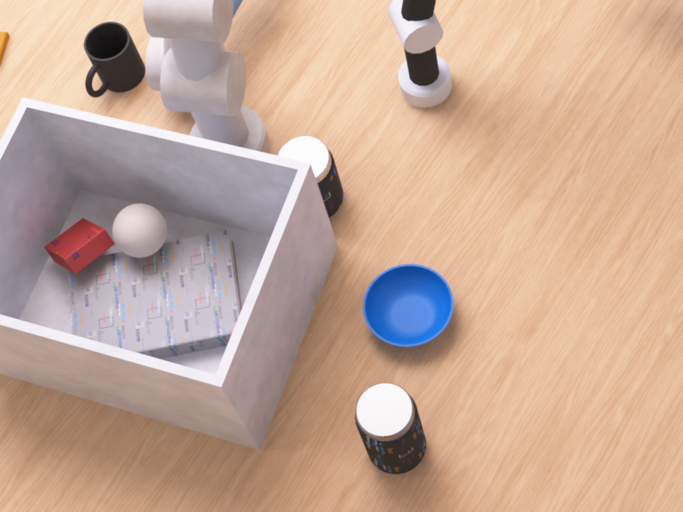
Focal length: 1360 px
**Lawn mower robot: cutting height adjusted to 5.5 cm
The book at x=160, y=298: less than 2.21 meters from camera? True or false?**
True

